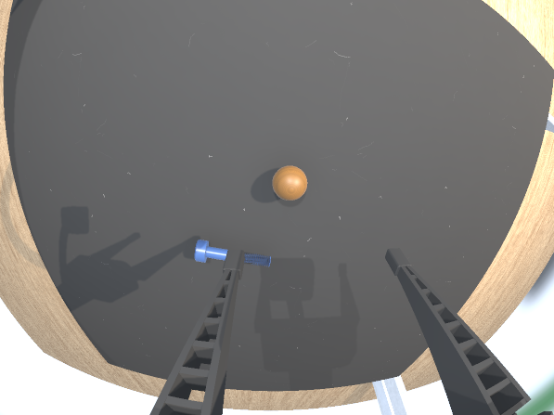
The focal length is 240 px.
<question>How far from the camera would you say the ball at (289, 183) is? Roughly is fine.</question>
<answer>25 cm</answer>
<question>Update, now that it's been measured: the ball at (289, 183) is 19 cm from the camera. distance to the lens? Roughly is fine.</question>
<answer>19 cm</answer>
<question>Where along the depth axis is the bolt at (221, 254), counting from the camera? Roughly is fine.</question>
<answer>24 cm</answer>
